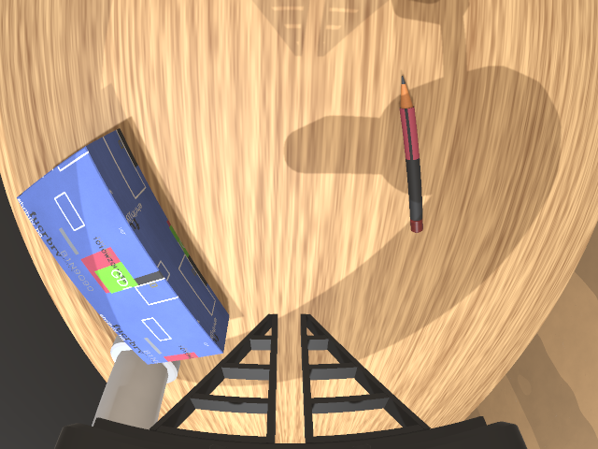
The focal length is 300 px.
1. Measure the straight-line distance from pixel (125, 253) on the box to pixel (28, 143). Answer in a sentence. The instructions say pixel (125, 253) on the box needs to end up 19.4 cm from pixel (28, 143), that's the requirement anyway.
From pixel (125, 253) on the box to pixel (28, 143) it is 15 cm.
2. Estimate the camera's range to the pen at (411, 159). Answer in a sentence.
The distance from the camera to the pen at (411, 159) is 20.8 cm.
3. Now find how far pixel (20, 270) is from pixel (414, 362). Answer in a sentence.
Between pixel (414, 362) and pixel (20, 270), the distance is 59.8 cm.
